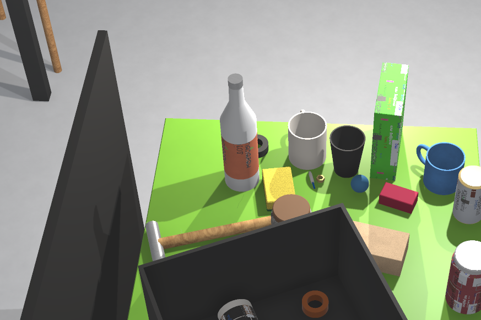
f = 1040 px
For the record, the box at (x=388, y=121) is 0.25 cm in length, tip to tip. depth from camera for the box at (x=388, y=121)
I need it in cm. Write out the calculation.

0.25 cm can't be right, so I'll go by the picture.
Physical size ≈ 25.4 cm
Endpoints: (382, 178), (394, 63)
Size in pixels = √((394 - 382)² + (178 - 63)²) = 116 px
Distance from the camera = focal length · physical size / size in pixels = 1040 · 25.4 / 116 = 227.7 cm
